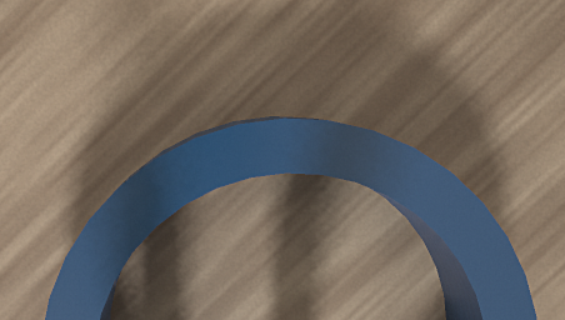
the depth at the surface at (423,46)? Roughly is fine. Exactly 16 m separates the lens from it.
That 16 m doesn't fit this picture. I'd estimate 16cm.
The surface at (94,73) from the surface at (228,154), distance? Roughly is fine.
~4cm
